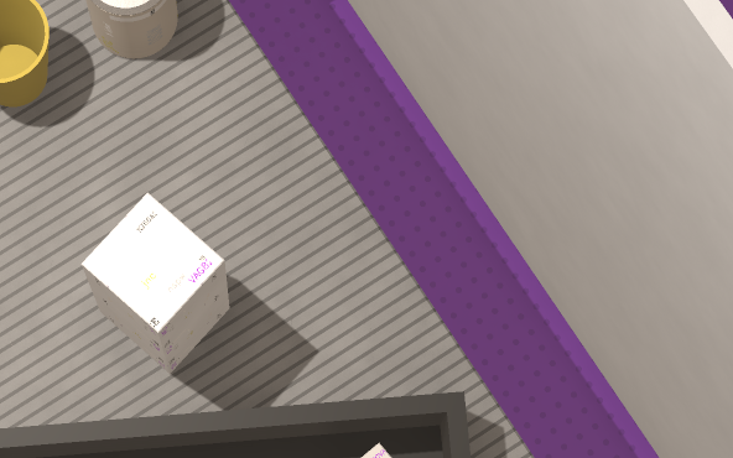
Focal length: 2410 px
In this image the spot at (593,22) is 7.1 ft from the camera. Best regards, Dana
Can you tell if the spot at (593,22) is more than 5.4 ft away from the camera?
yes

